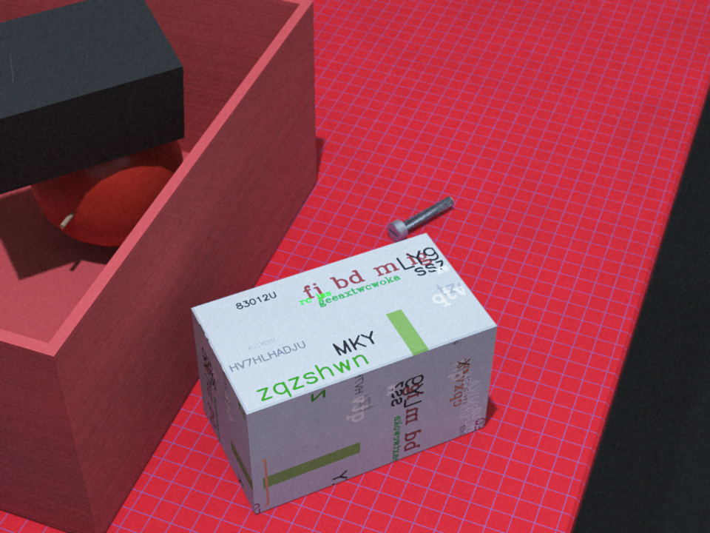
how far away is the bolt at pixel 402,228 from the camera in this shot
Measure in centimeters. About 66.1 centimeters
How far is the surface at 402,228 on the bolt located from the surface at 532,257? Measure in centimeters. About 7.3 centimeters
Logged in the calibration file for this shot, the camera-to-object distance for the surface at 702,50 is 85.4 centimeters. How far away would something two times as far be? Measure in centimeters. 170.8 centimeters
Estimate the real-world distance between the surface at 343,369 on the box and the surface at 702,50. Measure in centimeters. About 45 centimeters
